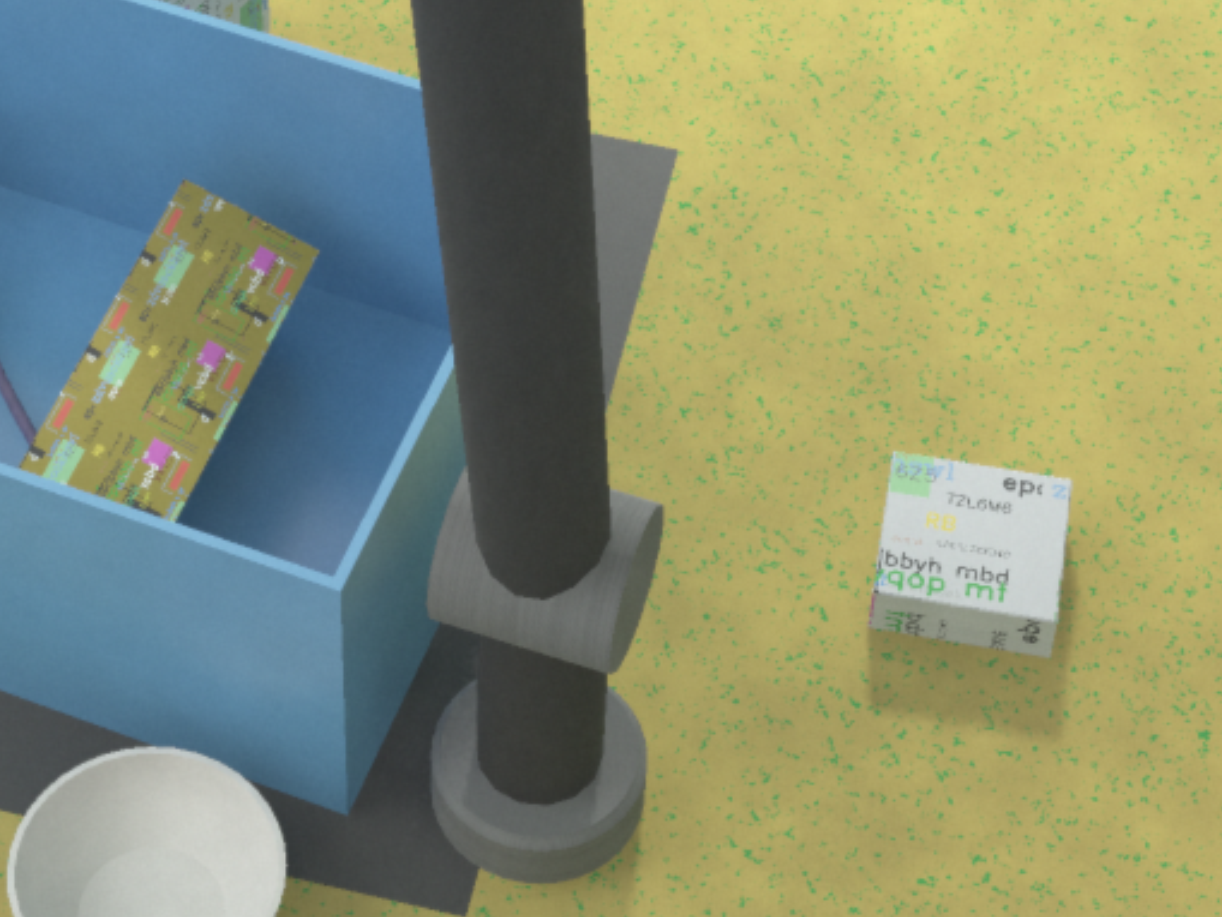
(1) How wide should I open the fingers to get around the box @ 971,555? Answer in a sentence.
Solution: The width across the box @ 971,555 works out to 0.08 m.
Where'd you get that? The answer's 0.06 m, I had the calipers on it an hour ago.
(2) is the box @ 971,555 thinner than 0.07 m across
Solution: yes
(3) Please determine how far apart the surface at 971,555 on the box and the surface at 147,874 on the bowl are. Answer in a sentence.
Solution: Going straight from the surface at 971,555 on the box to the surface at 147,874 on the bowl covers 0.29 m.
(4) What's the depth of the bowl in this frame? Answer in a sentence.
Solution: The camera depth at the bowl is 1.23 m.
